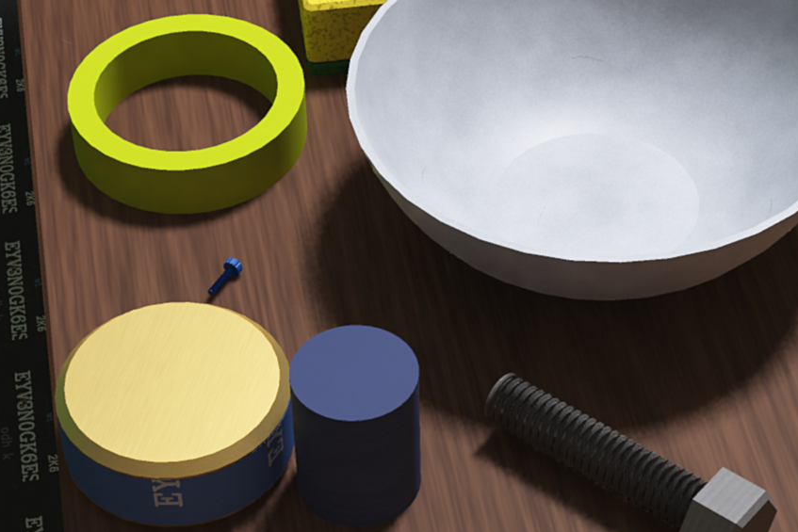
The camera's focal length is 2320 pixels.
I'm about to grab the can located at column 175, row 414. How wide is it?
8.2 centimeters
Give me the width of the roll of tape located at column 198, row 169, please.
9.5 centimeters
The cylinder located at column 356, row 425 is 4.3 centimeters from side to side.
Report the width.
4.3 centimeters
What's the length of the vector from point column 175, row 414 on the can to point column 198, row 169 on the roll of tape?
14 centimeters
